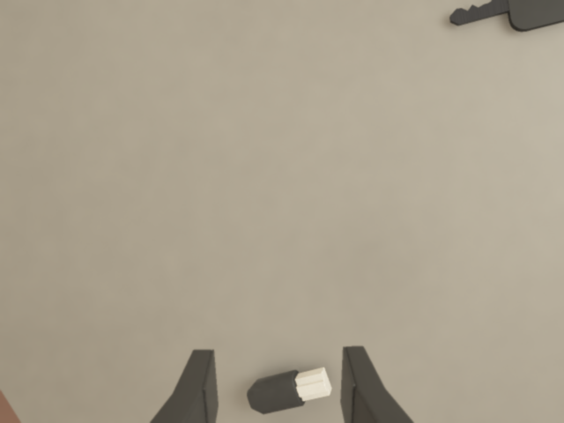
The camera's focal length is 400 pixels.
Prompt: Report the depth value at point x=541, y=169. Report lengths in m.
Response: 0.175m

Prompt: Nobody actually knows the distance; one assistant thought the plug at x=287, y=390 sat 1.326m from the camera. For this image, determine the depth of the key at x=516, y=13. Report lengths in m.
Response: 0.17m

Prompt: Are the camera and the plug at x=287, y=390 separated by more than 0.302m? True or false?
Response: False

